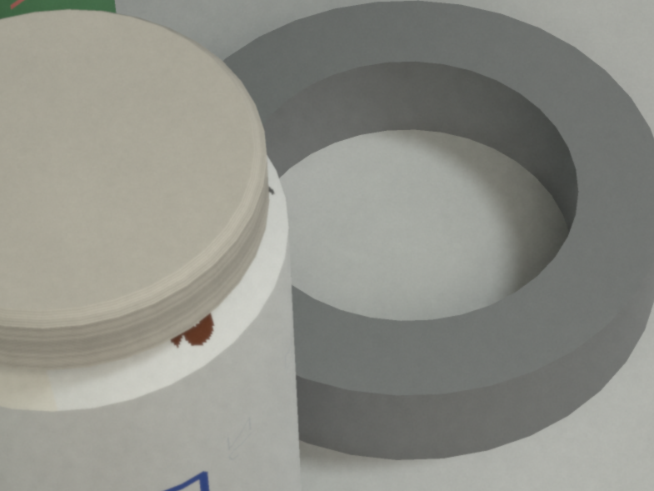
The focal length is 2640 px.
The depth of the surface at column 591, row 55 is 64.9 cm.
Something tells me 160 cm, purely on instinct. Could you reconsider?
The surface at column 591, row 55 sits 64.9 cm from the camera.
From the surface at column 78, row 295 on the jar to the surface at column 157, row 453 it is 3.9 cm.
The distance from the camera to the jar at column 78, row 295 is 41.2 cm.
